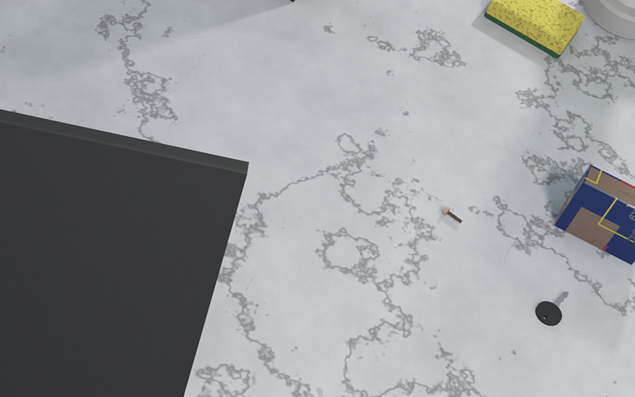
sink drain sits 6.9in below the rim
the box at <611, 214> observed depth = 41.9in.
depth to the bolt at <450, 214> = 42.4in.
